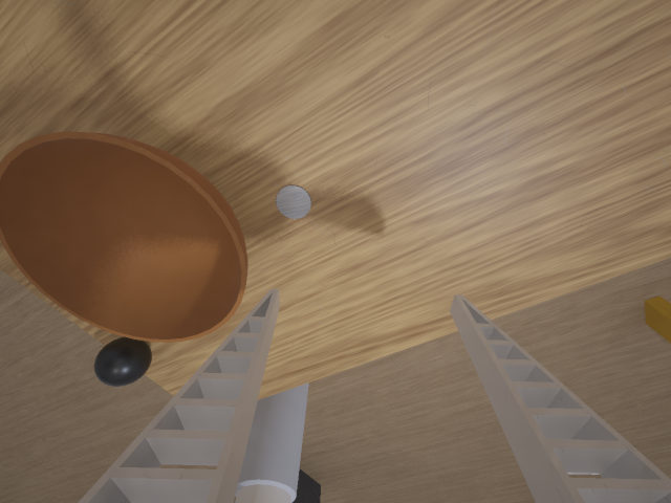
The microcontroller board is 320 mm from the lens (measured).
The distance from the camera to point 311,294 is 247 mm.
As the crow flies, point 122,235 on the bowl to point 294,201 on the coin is 132 mm.
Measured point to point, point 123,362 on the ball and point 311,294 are 172 mm apart.
